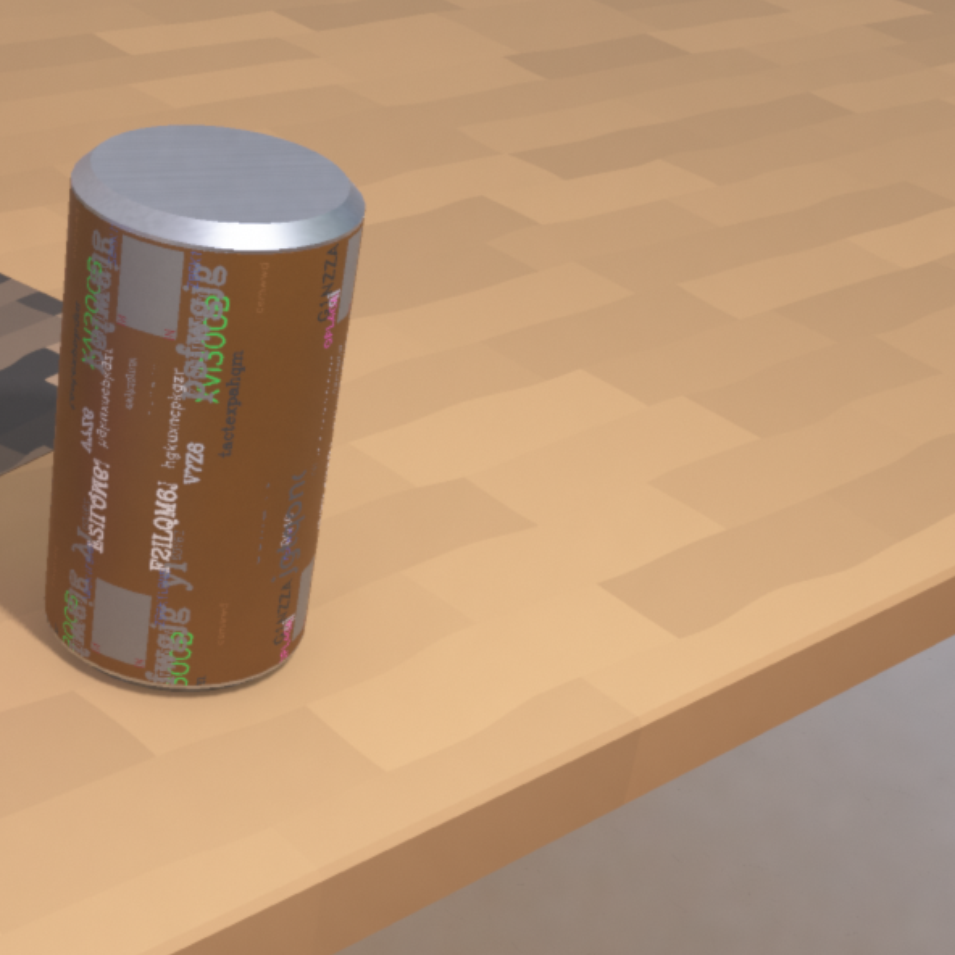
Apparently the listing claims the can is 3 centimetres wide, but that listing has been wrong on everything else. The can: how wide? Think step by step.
Distance ≈ 45.6 cm
Edges: (58, 389), (333, 428)
Size in pixels = √((333 - 58)² + (428 - 389)²) = 278 px
Focal length ≈ 1990 px
Actual size = distance · size in pixels / focal length = 45.6 · 278 / 1990 = 6.4 cm
